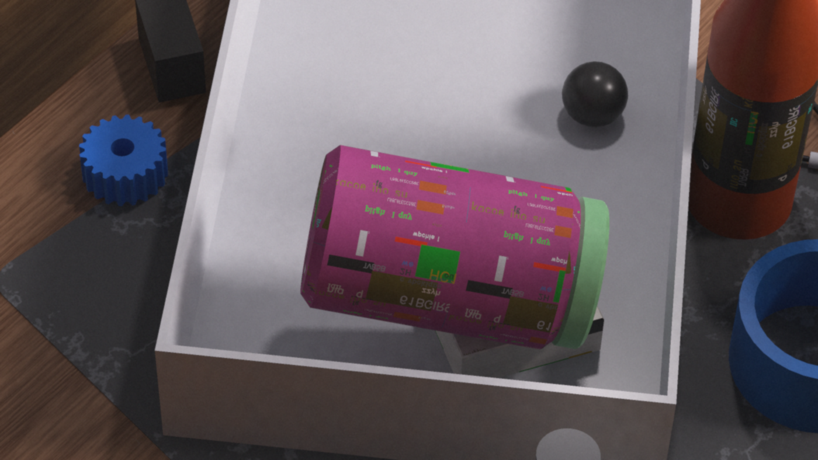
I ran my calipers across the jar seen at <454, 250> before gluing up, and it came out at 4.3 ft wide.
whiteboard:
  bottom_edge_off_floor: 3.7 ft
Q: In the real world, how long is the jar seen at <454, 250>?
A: 0.5 ft
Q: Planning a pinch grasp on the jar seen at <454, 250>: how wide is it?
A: About 0.3 ft, going by the photo. Is 4.3 ft a typo?
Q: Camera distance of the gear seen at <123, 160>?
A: 4.8 ft
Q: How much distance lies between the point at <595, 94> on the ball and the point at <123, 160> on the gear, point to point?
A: 0.9 ft
